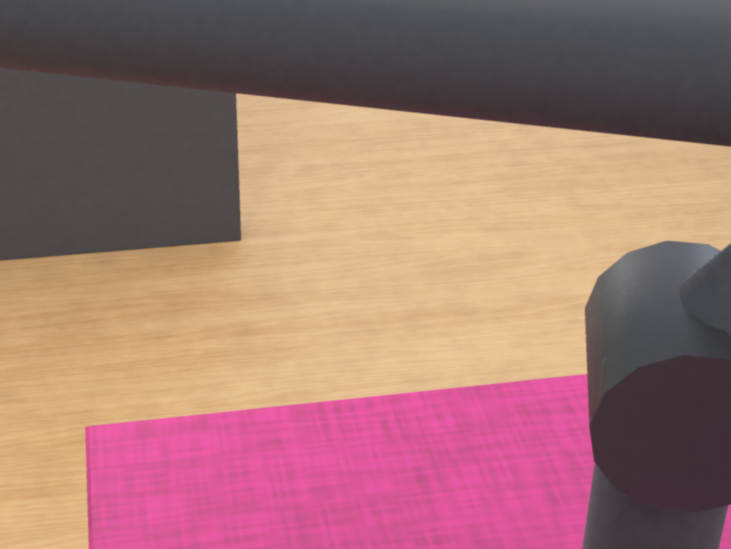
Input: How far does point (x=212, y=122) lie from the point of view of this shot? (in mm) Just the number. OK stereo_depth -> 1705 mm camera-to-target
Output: 1705
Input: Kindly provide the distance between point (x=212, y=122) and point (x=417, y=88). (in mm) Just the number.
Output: 1461
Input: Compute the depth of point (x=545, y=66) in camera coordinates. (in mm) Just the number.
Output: 254
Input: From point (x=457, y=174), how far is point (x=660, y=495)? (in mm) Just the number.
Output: 1734
